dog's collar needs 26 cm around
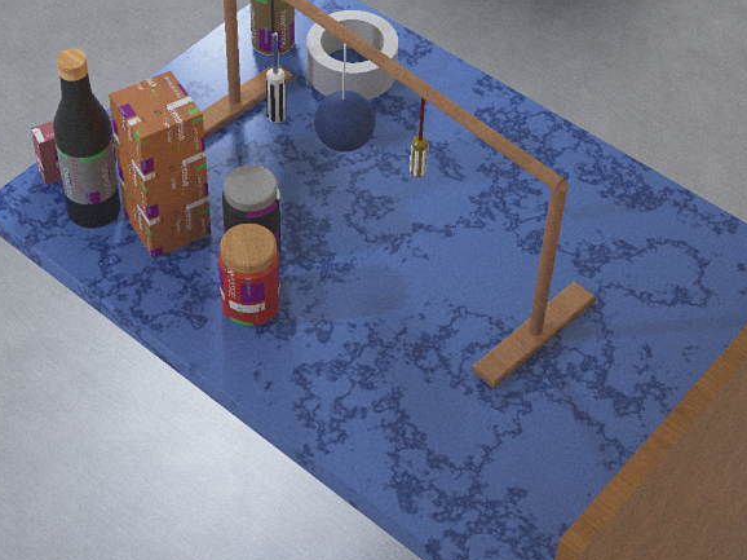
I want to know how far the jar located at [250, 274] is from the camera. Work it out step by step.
Actual size ≈ 5.9 cm
Edge pixels: (220, 275), (278, 273)
Apparent size = √((278 − 220)² + (275 − 273)²) = 58 px
Focal length ≈ 1610 px
Distance = focal length × actual size ÷ apparent size = 1610 × 5.9 ÷ 58 = 163.8 cm
